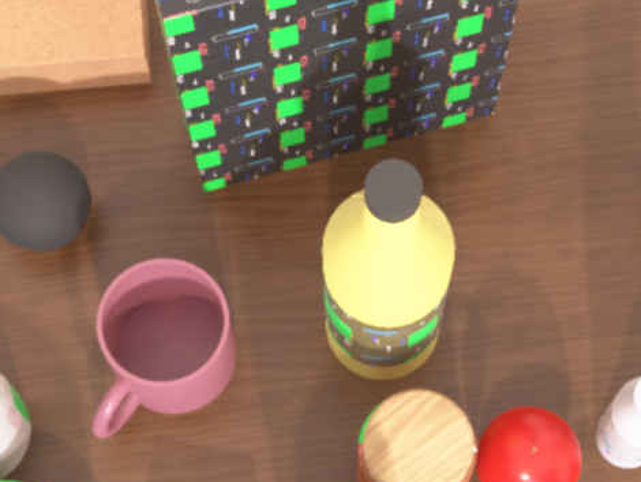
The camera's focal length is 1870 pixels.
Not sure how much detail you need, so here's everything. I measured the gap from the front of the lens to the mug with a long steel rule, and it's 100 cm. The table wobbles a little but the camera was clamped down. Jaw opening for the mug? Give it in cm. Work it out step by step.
Distance from the camera = 100.0 cm (from the question)
Edge pixels: (101, 346), (236, 353)
Size in the image = sqrt((236 - 101)^2 + (353 - 346)^2) = 135 px
True size = distance from the camera * size in the image / focal length = 100.0 * 135 / 1870 = 7.2 cm
